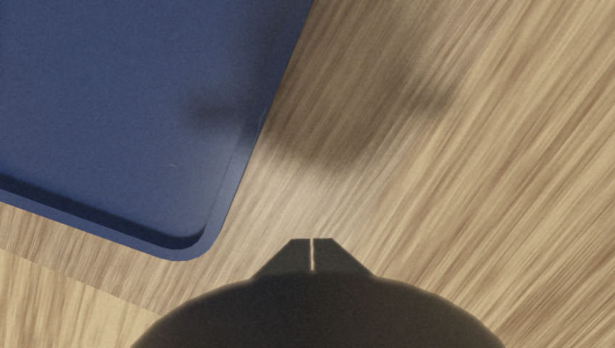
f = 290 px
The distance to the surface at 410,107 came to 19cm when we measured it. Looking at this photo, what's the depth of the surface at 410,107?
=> The camera is 19cm from the surface at 410,107.
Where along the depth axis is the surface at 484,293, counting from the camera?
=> The depth is 24cm.
